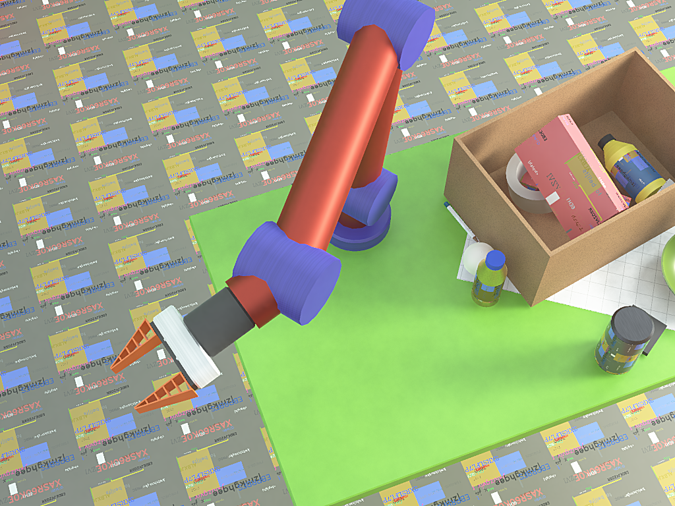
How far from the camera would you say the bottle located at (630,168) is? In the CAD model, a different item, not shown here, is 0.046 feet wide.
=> approx. 6 feet
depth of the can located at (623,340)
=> approx. 5.3 feet
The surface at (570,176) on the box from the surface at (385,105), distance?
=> approx. 1.1 feet
